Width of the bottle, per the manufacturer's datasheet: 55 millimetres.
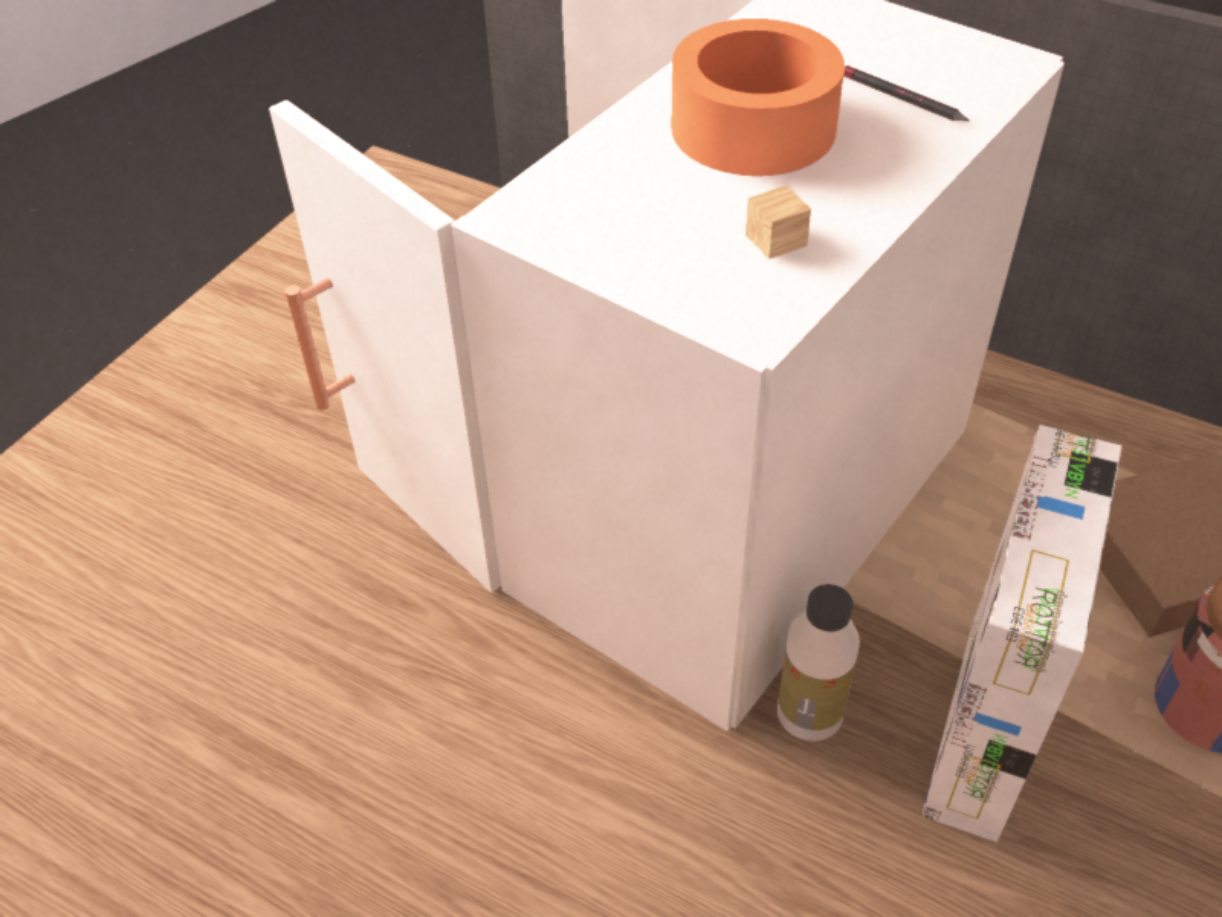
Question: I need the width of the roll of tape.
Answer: Approximately 126 millimetres.

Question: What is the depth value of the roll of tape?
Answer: Approximately 912 millimetres.

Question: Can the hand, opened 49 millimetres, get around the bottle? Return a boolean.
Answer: False

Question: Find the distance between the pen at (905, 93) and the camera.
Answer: Approximately 1006 millimetres.

